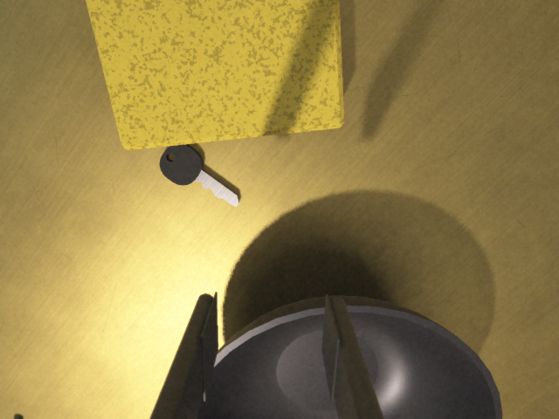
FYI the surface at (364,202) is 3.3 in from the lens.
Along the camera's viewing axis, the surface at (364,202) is 3.3 in out.
